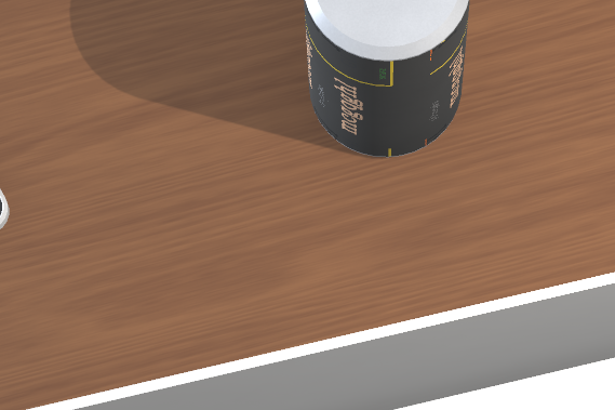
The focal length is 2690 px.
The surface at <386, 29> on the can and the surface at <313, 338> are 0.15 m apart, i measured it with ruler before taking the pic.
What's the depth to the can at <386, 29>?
1.015 m
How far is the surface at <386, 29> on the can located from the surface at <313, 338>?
0.15 m
